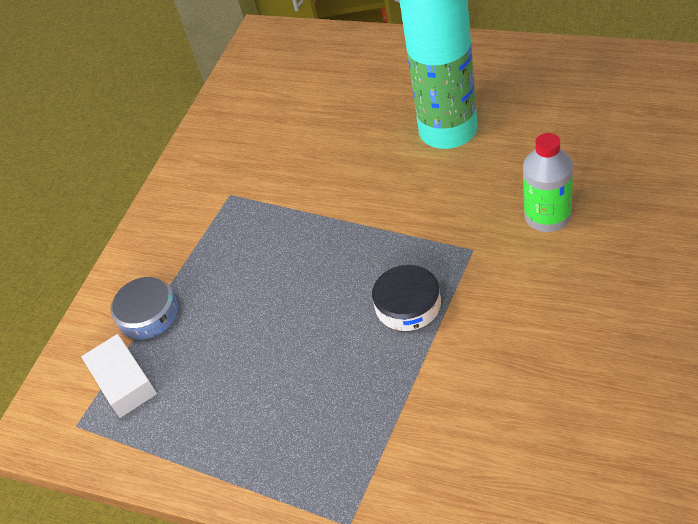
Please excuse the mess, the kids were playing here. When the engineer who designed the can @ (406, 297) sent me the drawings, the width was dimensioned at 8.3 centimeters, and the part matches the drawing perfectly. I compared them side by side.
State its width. 8.3 centimeters
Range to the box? 114.3 centimeters
